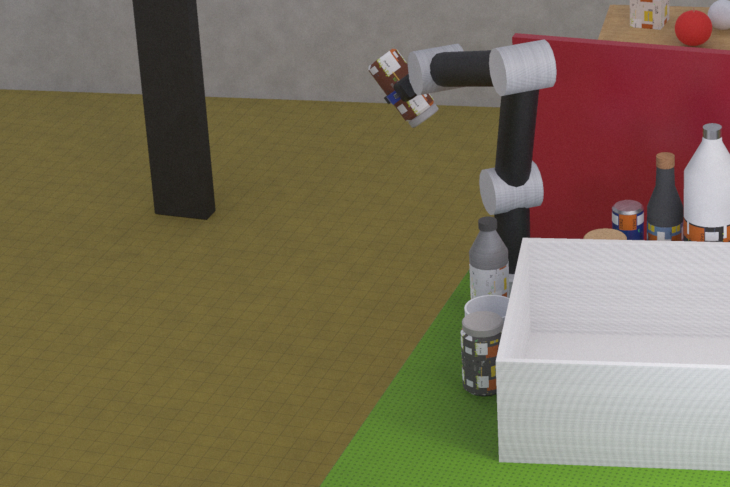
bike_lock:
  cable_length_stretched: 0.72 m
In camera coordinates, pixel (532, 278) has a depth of 3.67 m.
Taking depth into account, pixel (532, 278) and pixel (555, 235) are 0.56 m apart.
